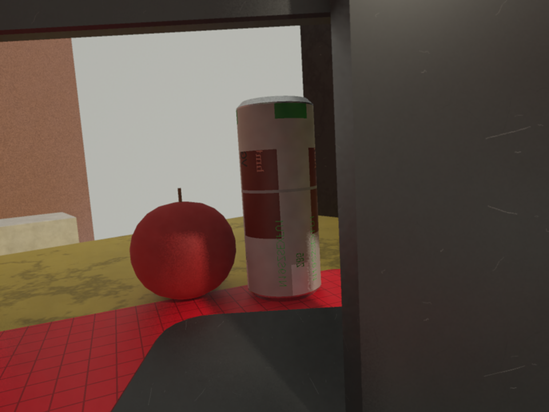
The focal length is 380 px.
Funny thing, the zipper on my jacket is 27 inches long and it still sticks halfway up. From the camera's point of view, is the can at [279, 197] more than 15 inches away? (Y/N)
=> N
